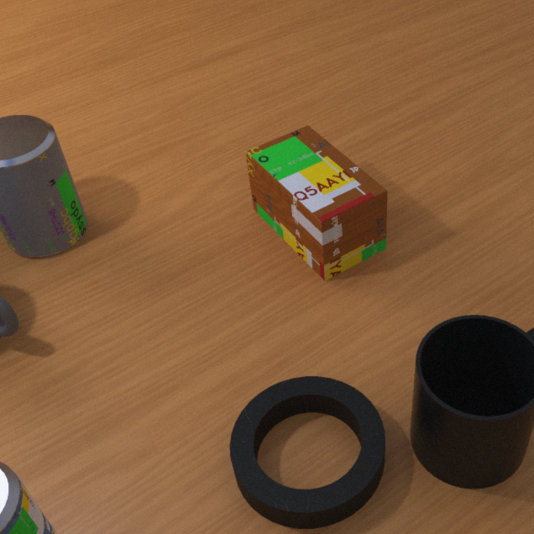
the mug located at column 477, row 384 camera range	56 centimeters.
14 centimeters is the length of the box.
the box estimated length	14 centimeters.
